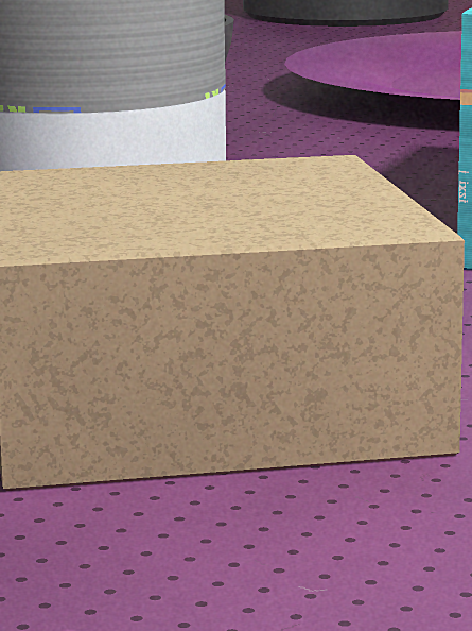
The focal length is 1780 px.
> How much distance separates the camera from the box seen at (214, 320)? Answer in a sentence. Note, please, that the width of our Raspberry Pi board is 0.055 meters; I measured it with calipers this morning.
The camera is 0.336 meters from the box seen at (214, 320).
